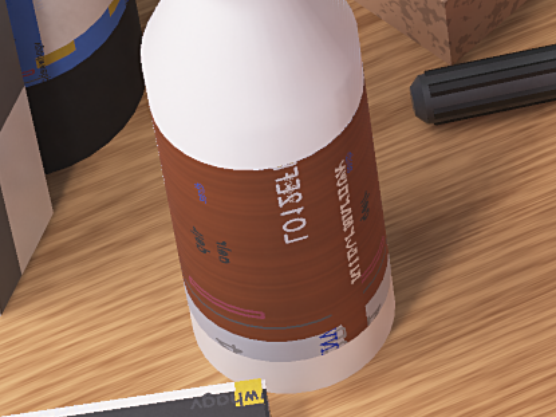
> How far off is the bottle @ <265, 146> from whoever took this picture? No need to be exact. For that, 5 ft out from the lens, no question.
5 ft
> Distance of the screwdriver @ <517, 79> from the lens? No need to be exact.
about 6 ft
